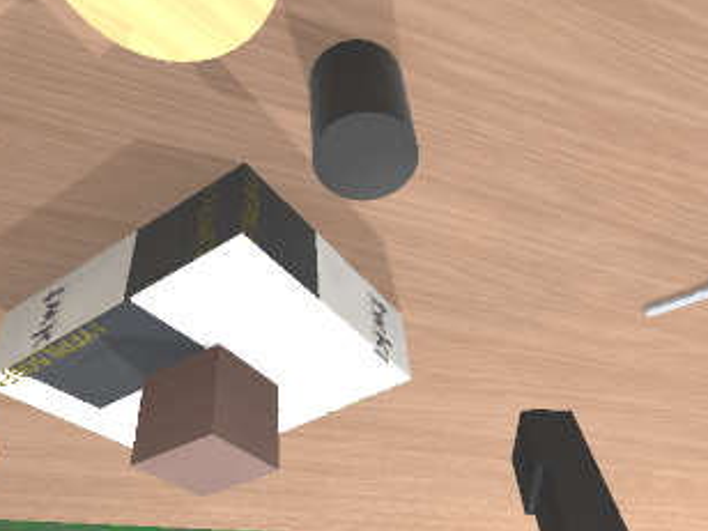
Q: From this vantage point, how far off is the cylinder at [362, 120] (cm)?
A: ~15.3 centimeters
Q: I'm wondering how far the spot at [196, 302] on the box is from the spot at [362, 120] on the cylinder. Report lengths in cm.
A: ~8.2 centimeters
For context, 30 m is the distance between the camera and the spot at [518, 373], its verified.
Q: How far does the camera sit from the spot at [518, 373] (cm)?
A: Roughly 30.3 centimeters. The 30 m figure must have the wrong number or unit.
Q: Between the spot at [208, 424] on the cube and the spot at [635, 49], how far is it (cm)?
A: ~16.9 centimeters
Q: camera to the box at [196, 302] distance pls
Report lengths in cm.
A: ~19.6 centimeters
